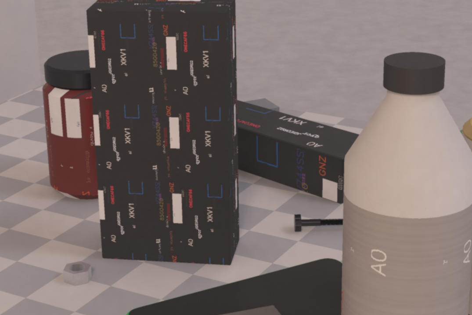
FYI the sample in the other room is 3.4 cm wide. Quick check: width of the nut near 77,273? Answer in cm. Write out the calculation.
Distance from the camera ~ 72.6 cm
Endpoints: (63, 274), (91, 272)
Size in pixels = sqrt((91 - 63)**2 + (274 - 272)**2) = 28 px
Focal length ~ 1140 px
Real size = distance from the camera * size in pixels / focal length = 72.6 * 28 / 1140 = 1.8 cm
